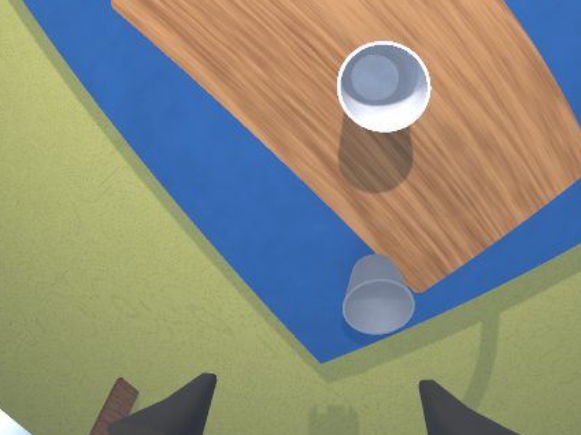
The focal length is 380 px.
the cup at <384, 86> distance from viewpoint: 40 centimeters
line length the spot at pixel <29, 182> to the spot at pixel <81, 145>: 41.2 centimeters
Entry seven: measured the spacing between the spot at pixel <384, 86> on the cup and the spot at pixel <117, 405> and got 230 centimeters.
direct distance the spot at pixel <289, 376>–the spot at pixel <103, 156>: 140.2 centimeters
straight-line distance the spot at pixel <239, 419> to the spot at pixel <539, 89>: 233.8 centimeters
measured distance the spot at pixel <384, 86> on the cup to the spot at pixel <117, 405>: 230 centimeters
